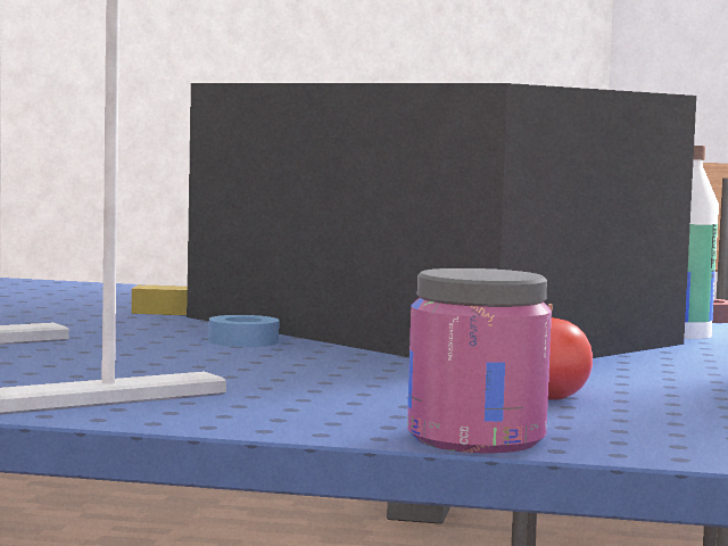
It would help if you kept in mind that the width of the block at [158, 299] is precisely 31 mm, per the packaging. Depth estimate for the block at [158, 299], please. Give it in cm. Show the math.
Actual size ≈ 3.1 cm (given)
Opposite edges: (158, 314), (159, 286)
Size in pixels = √((159 − 158)² + (314 − 286)²) = 28 px
Focal length ≈ 1460 px
Depth = focal length × actual size / size in pixels = 1460 × 3.1 / 28 = 161.6 cm
